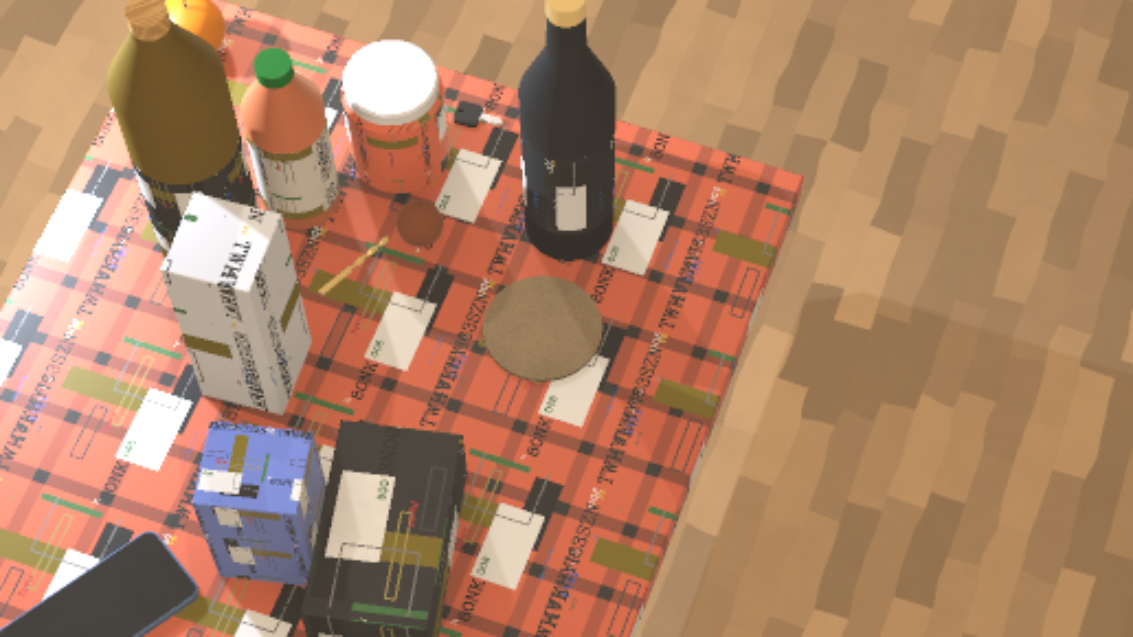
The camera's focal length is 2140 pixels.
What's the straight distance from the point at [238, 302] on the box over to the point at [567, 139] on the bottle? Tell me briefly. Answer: That's roughly 0.28 m.
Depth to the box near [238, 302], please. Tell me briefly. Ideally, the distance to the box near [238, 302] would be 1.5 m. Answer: Approximately 1.6 m.
